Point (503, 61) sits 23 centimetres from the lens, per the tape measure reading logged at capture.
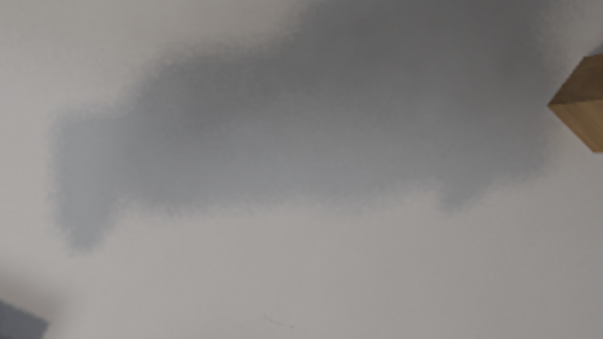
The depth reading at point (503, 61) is 23 centimetres.
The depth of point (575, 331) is 24 centimetres.
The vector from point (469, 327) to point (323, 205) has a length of 7 centimetres.
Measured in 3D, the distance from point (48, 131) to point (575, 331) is 19 centimetres.
